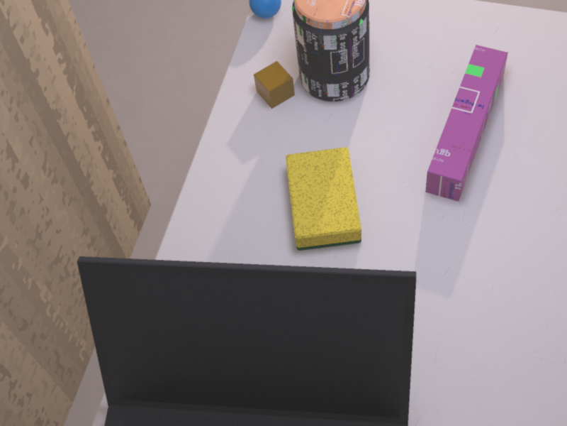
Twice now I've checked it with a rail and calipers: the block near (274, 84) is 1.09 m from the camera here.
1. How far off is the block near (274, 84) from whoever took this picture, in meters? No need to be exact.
1.09 m
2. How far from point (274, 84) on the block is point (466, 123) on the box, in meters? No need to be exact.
Roughly 0.23 m
